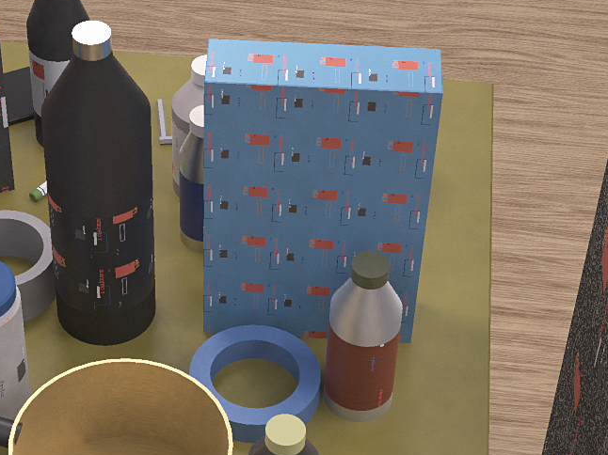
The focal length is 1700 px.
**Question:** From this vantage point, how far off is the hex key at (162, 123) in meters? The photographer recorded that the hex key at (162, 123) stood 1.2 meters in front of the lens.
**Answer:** 1.2 meters

